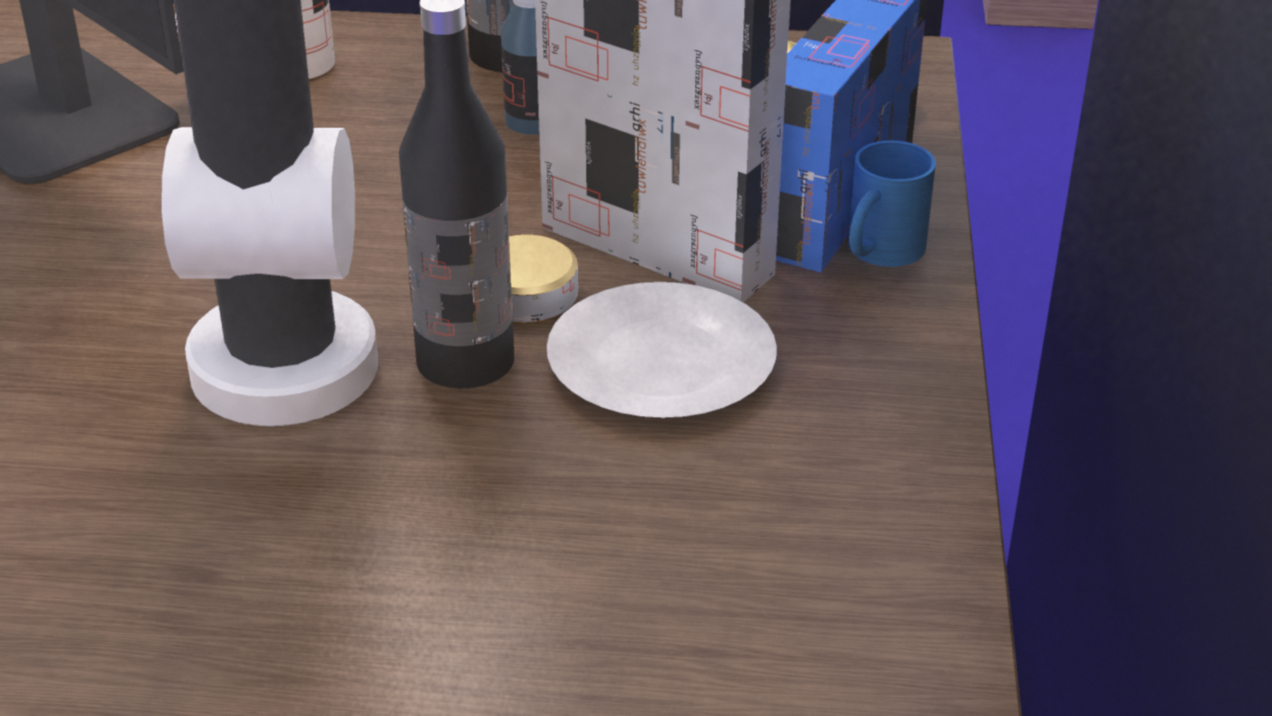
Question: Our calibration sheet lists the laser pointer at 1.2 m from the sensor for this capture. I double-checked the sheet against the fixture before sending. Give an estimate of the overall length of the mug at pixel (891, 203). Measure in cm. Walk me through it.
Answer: Distance from the camera ≈ 154.0 cm
Opposite edges: (886, 265), (897, 141)
Apparent size = √((897 - 886)² + (265 - 141)²) = 124 px
Focal length ≈ 1850 px
Real size = distance from the camera · apparent size / focal length = 154.0 · 124 / 1850 = 10.3 cm
